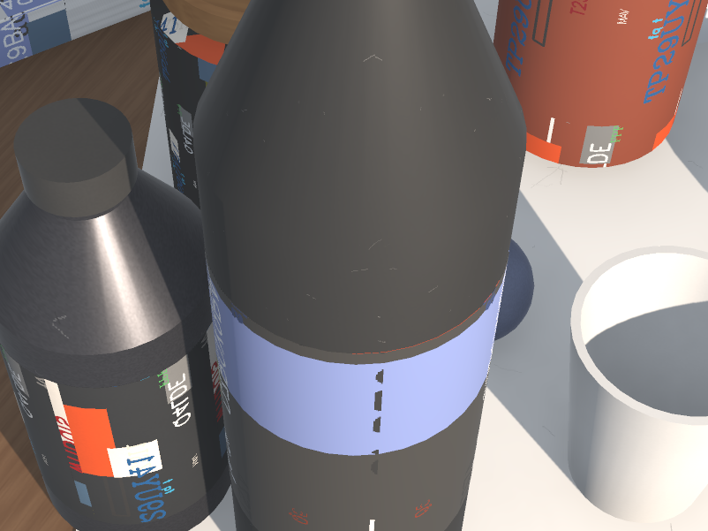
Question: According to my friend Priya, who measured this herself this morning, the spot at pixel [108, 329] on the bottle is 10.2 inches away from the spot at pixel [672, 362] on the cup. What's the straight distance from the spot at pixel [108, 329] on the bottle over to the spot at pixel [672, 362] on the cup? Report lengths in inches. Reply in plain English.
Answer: A string stretched from the spot at pixel [108, 329] on the bottle to the spot at pixel [672, 362] on the cup would measure 10.2 inches.

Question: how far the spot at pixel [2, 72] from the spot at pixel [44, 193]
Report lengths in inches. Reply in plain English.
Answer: A straight line from the spot at pixel [2, 72] to the spot at pixel [44, 193] would be 13.6 inches long.

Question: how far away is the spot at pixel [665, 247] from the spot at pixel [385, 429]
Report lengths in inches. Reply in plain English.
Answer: The direct distance between the spot at pixel [385, 429] and the spot at pixel [665, 247] works out to 6.9 inches.

